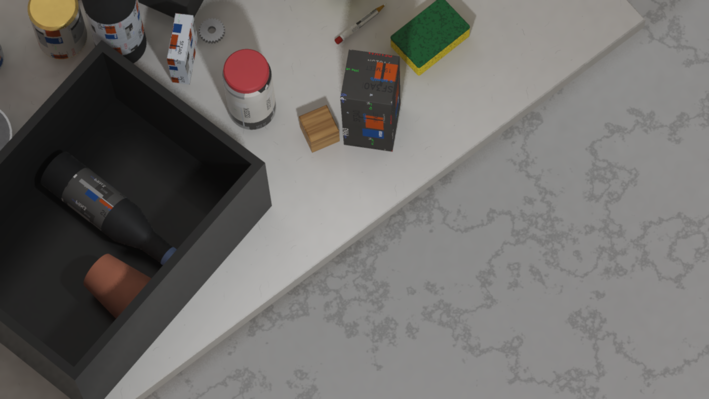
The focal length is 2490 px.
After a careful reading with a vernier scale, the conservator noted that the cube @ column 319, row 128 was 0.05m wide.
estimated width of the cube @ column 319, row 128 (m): 0.05
